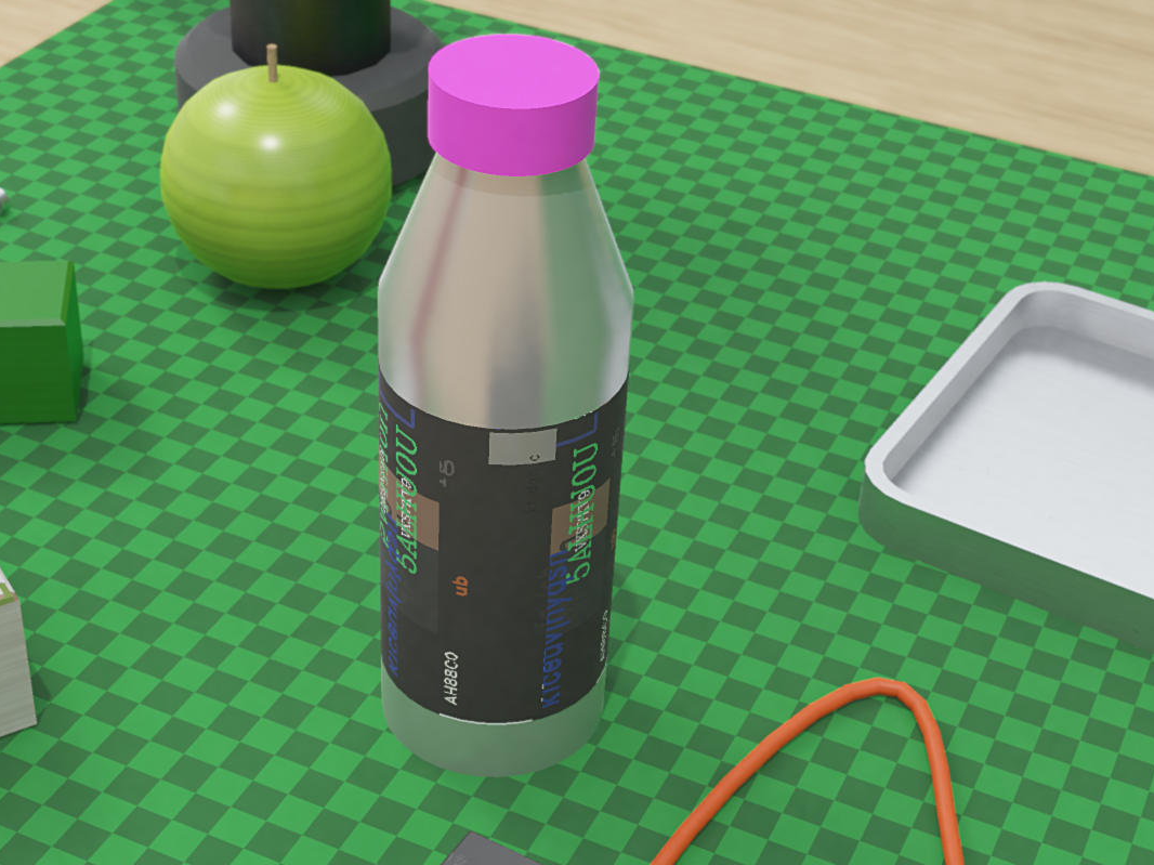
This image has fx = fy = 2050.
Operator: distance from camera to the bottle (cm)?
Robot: 37.6 centimeters
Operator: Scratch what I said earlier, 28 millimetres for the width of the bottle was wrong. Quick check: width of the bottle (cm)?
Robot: 4.7 centimeters
